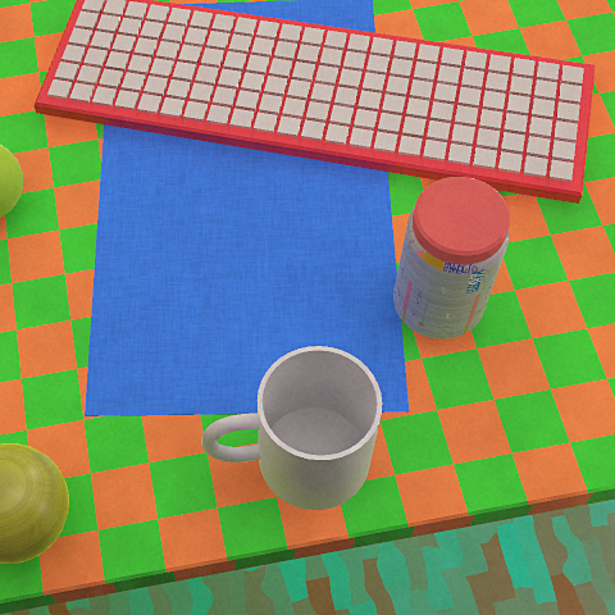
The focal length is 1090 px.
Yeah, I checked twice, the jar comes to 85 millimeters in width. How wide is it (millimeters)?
From what you told me, 85 millimeters.
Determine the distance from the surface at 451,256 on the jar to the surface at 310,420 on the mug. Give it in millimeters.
208 millimeters
